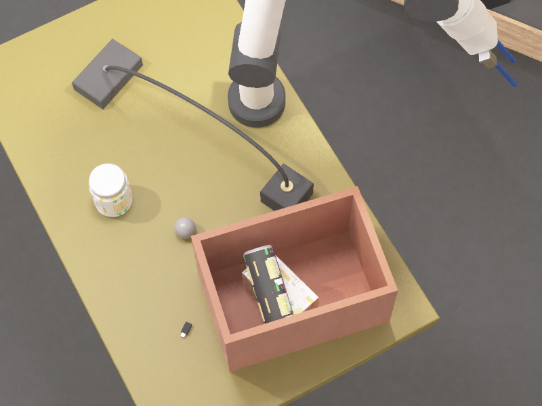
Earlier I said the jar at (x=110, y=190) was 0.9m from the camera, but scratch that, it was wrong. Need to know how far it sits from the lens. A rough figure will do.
~2.1m
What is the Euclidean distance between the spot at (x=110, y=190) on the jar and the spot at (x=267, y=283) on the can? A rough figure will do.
~0.3m
